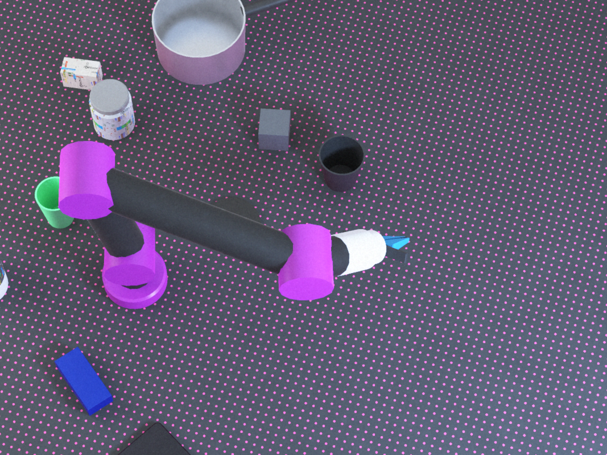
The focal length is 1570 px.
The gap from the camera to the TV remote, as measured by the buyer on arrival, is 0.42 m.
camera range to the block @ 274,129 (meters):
2.8
